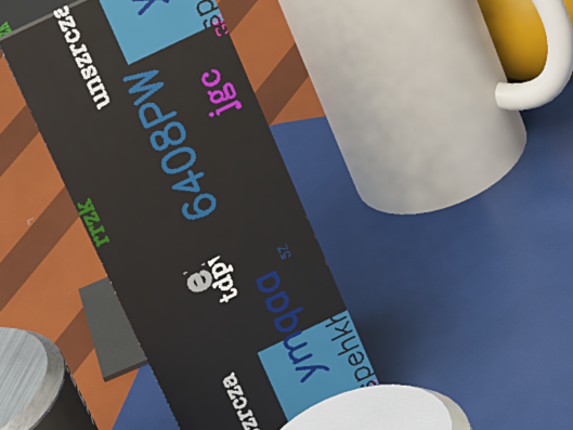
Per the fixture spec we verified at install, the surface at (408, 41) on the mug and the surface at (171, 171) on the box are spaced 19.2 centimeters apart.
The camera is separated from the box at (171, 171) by 131.1 centimeters.
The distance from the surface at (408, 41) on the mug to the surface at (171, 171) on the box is 19.2 centimeters.
